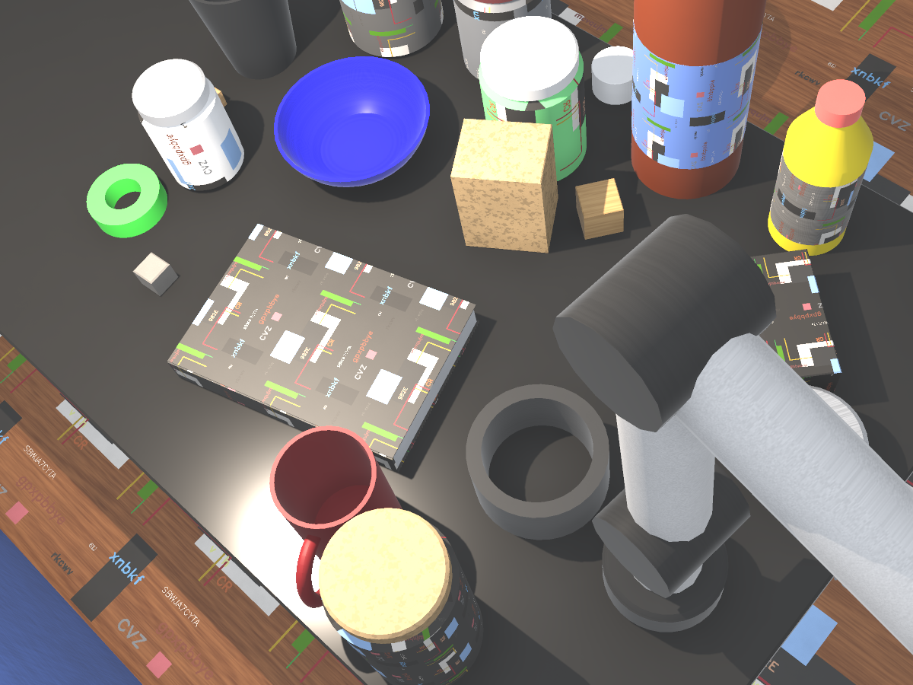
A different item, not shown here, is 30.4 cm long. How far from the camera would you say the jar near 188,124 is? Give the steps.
True size ≈ 11.1 cm
Endpoints: (154, 65), (224, 183)
Size in the image = √((224 - 154)² + (183 - 65)²) = 137 px
Focal length ≈ 1080 px
Distance from the camera = focal length · true size / size in the image = 1080 · 11.1 / 137 = 87.5 cm
